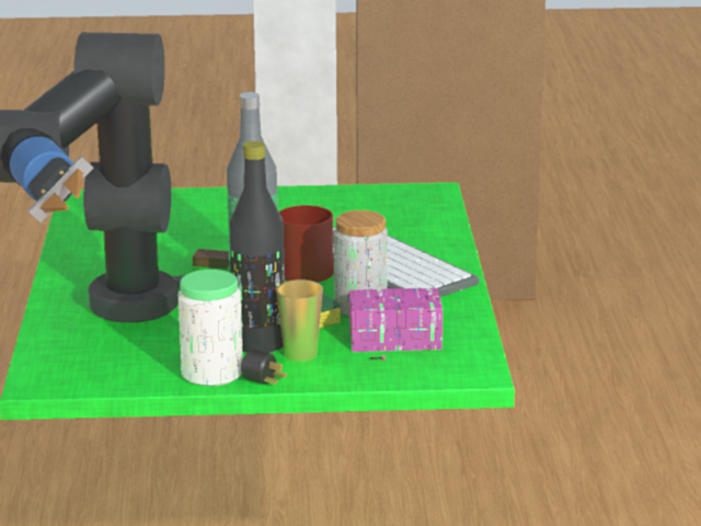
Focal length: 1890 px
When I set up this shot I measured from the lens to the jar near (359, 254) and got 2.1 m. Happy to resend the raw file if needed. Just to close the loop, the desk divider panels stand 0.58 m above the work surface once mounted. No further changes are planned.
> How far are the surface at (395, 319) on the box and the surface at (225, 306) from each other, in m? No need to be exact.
about 0.2 m
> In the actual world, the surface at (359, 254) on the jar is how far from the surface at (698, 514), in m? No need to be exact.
about 1 m
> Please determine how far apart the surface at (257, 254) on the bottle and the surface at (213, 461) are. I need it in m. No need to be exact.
about 1.1 m
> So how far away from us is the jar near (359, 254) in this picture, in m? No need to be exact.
2.1 m
